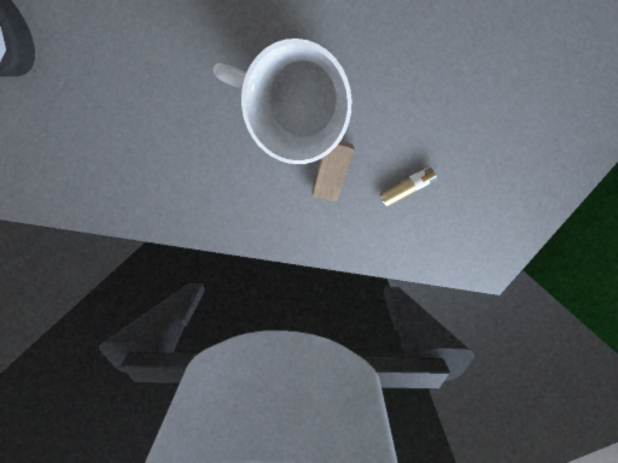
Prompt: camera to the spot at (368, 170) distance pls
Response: about 12 inches

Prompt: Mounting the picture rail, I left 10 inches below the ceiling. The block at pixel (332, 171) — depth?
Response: about 11 inches

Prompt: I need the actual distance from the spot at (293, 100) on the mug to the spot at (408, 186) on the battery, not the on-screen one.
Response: about 7 inches

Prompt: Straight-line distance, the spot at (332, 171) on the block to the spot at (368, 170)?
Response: about 2 inches

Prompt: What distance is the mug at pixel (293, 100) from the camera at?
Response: about 10 inches

